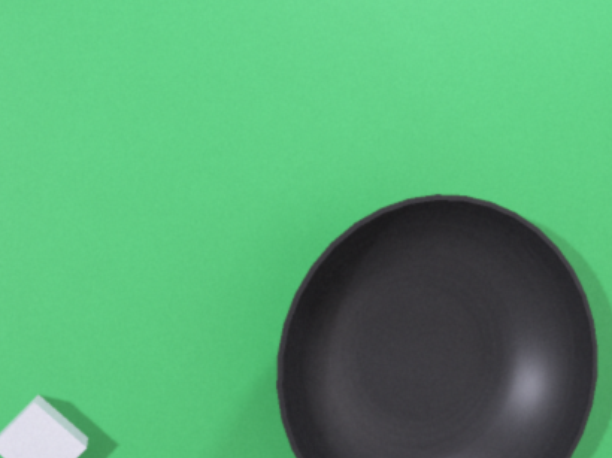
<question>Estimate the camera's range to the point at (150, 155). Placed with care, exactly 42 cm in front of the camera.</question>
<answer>42 cm</answer>
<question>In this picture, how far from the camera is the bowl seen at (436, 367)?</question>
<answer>45.1 cm</answer>
